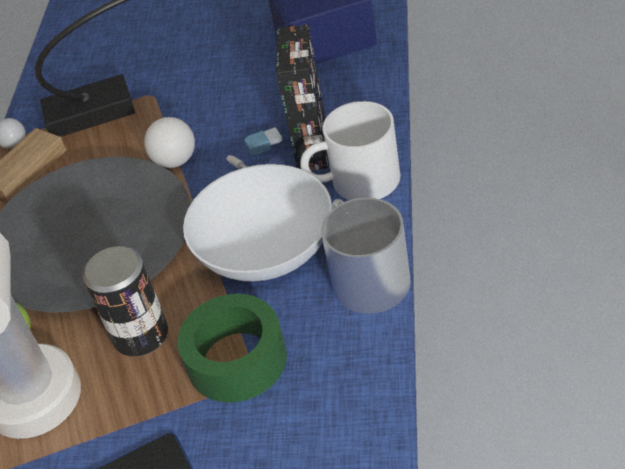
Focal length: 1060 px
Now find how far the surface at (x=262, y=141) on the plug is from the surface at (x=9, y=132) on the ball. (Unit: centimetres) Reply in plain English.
roughly 36.1 cm
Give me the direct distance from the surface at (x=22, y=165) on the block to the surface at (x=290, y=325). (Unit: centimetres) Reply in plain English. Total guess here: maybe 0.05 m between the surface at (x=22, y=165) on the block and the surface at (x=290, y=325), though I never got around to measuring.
About 47.6 cm apart.
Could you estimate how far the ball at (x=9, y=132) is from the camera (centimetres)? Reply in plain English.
I'd say 148.1 cm.
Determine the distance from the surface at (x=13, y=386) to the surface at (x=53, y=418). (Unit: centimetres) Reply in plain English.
5.9 cm
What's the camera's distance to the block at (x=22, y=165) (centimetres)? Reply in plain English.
Roughly 144.2 cm from the viewpoint.
